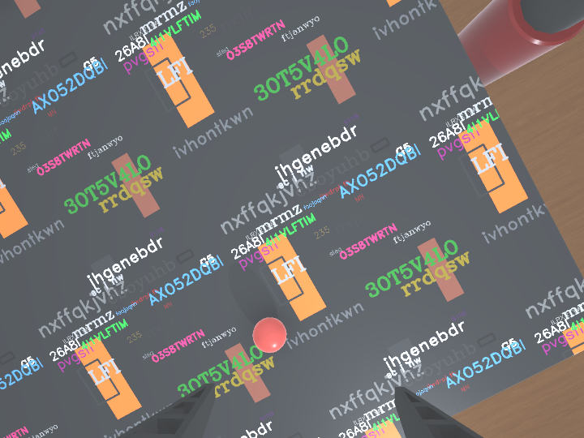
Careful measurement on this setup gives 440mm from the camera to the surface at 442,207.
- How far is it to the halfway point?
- 220mm
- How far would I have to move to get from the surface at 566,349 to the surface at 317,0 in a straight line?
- 509mm
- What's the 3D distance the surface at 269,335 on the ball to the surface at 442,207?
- 251mm
